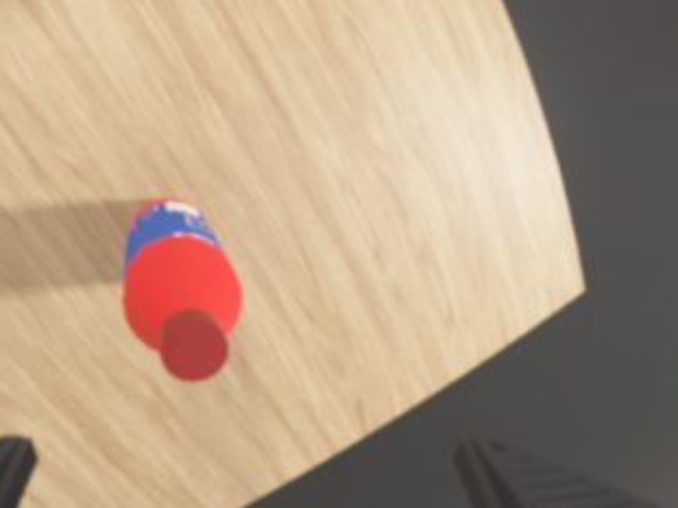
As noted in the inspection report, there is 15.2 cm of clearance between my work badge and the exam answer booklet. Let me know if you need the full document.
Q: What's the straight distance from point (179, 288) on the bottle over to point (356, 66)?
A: Approx. 24.7 cm
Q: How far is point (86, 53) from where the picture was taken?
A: Approx. 32.5 cm
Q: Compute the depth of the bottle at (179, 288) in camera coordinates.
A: Approx. 23.4 cm
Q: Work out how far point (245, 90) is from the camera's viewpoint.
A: Approx. 37.4 cm
